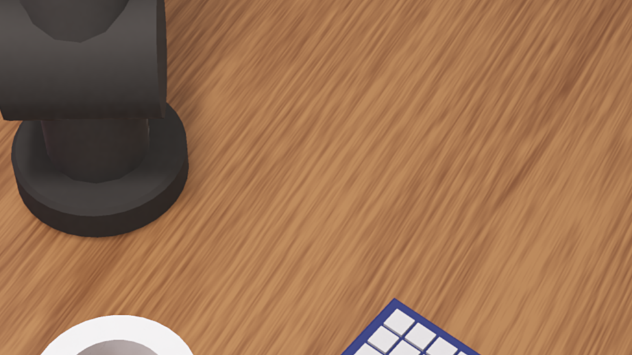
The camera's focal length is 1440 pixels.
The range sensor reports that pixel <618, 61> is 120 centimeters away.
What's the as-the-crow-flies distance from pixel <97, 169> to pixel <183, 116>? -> About 12 centimeters.
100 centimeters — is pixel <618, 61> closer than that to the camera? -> No.
